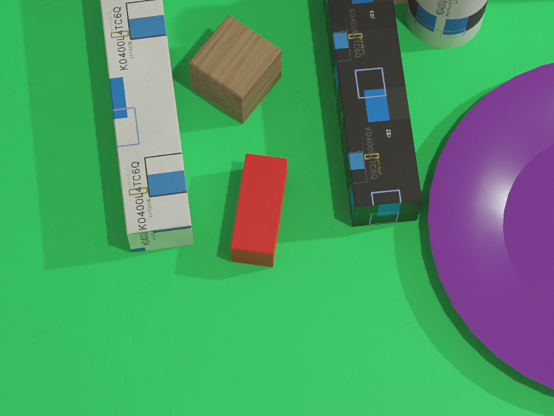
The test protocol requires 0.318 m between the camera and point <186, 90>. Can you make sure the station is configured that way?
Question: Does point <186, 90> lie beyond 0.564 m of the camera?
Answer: yes

